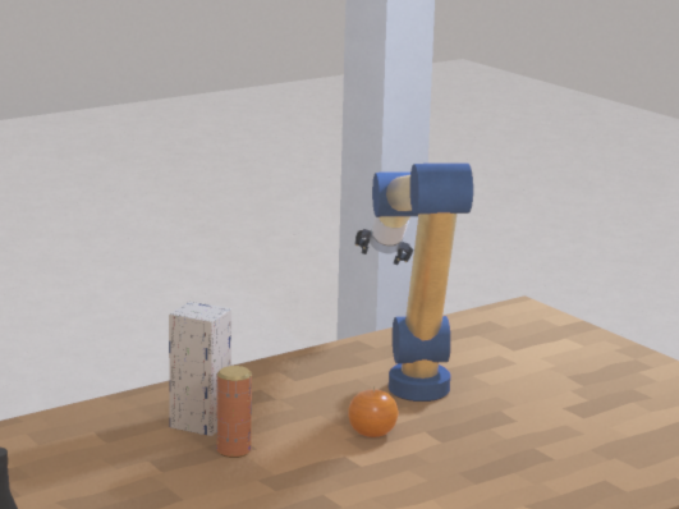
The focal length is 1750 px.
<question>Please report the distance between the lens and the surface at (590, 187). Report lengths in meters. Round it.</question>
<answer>I'd say 6.7 metres.</answer>
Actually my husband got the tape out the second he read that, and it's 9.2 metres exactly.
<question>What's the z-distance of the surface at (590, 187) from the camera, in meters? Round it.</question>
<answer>9.2 metres.</answer>
